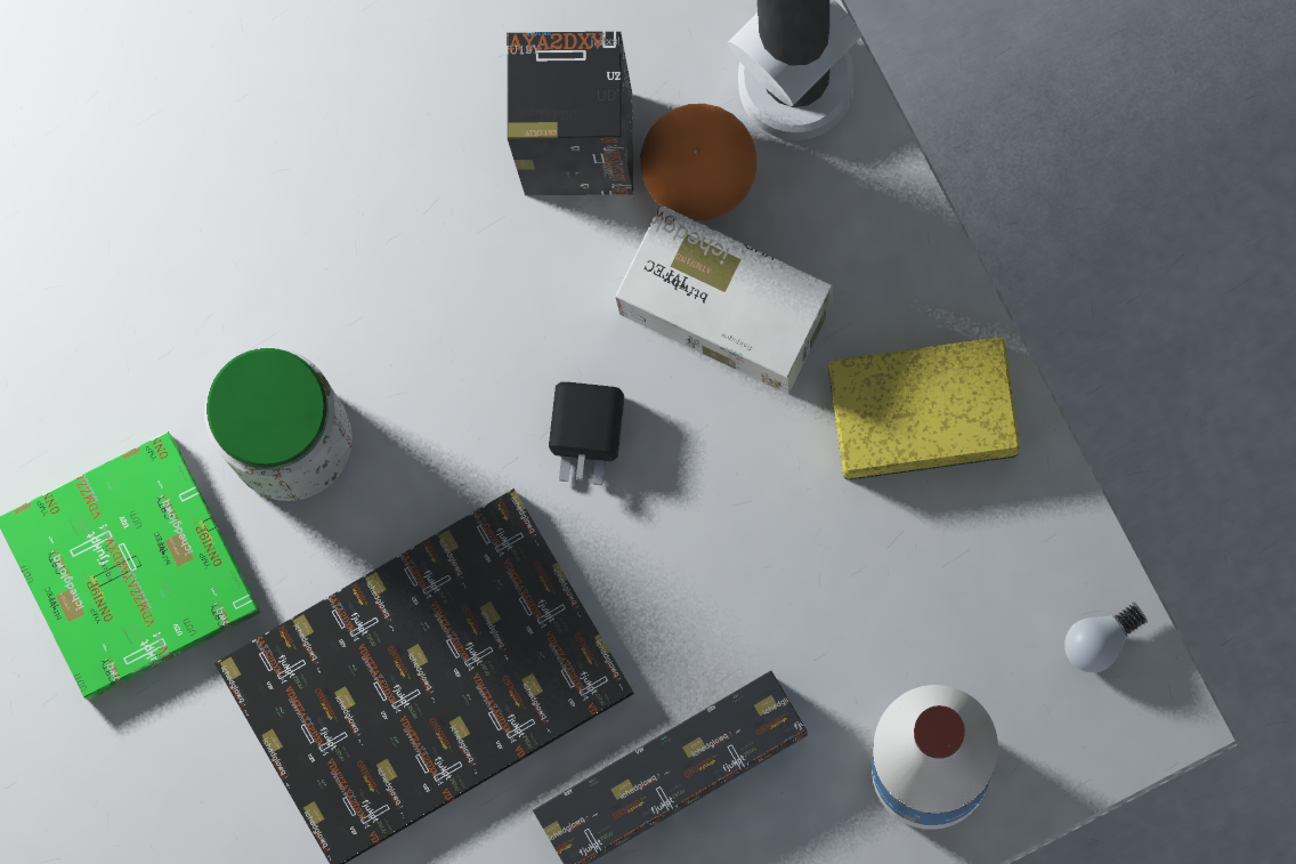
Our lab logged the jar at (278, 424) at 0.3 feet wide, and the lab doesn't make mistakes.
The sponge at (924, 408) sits 13.1 feet from the camera.
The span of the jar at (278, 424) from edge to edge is 0.3 feet.
